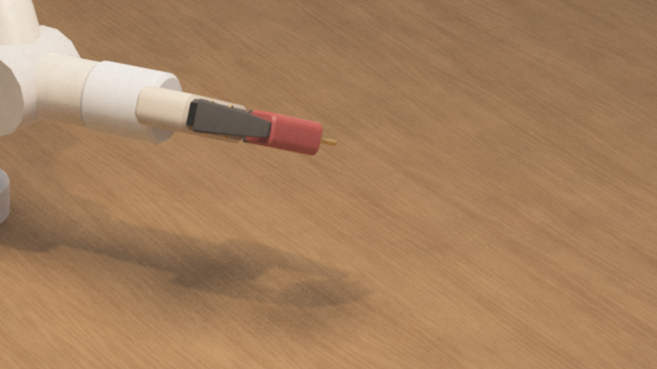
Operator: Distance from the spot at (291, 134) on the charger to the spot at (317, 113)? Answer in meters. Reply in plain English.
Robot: Estimated: 0.48 metres.
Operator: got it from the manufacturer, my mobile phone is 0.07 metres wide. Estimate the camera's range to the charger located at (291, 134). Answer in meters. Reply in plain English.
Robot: I'd estimate 2.6 metres.
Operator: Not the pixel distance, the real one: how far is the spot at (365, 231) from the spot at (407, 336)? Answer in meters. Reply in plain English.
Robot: About 0.19 metres.
